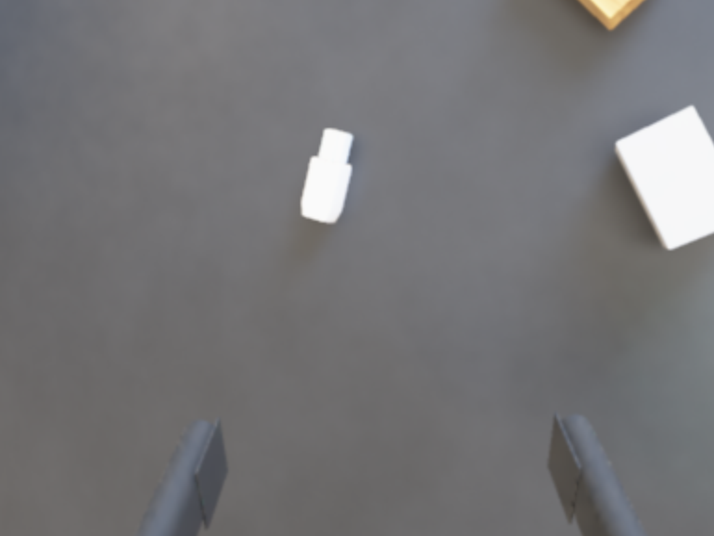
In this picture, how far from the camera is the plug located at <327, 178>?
26.5 cm.
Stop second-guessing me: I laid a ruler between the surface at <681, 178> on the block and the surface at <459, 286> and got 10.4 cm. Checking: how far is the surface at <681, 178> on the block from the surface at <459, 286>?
10.4 cm.
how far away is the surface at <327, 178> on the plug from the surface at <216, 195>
8.2 cm.
